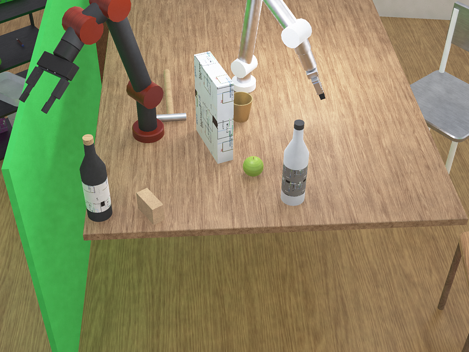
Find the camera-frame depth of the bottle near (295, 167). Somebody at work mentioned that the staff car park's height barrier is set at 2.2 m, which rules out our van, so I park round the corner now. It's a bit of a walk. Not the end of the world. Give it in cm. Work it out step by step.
True size ≈ 7.4 cm
Edges: (283, 161), (308, 163)
Size in pixels = √((308 − 283)² + (163 − 161)²) = 25 px
Focal length ≈ 710 px
Depth = focal length × true size / size in pixels = 710 × 7.4 / 25 = 210.2 cm
